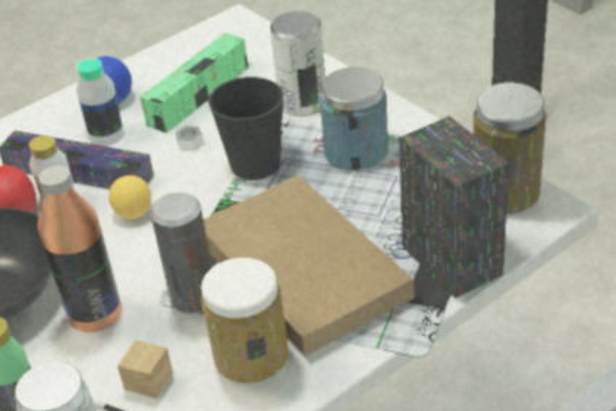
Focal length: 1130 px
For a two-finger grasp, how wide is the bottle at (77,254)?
59 mm
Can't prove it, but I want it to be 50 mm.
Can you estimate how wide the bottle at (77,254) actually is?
59 mm
